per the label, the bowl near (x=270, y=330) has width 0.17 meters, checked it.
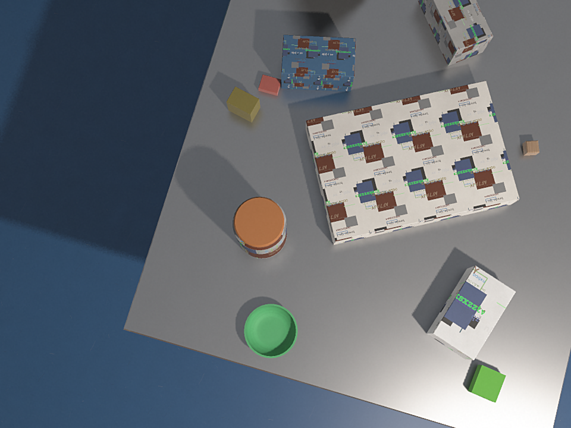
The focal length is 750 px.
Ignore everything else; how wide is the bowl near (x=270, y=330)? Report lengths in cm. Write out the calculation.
Actual size ≈ 17.0 cm (as stated)
There's nothing to calculate: the width is 17.0 cm.
